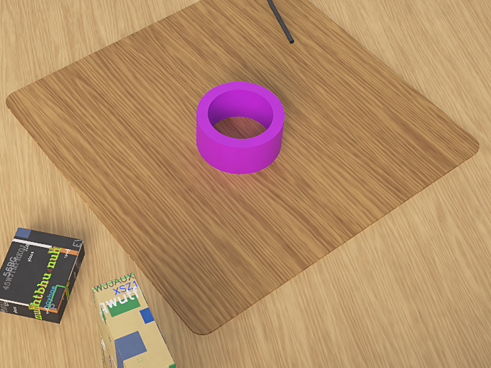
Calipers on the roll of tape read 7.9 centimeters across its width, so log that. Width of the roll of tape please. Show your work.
Real size ≈ 7.9 cm (given)
So the width is 7.9 cm.
